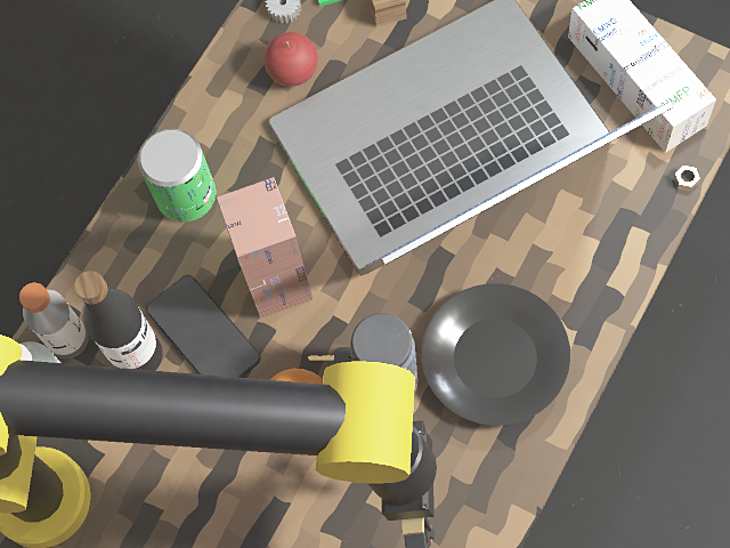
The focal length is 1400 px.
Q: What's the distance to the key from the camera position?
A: 1.62 m
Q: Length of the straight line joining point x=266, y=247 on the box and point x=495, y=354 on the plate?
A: 0.31 m
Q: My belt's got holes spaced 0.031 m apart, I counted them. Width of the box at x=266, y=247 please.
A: 0.07 m
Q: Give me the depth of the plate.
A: 1.61 m
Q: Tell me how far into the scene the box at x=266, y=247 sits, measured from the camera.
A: 1.47 m
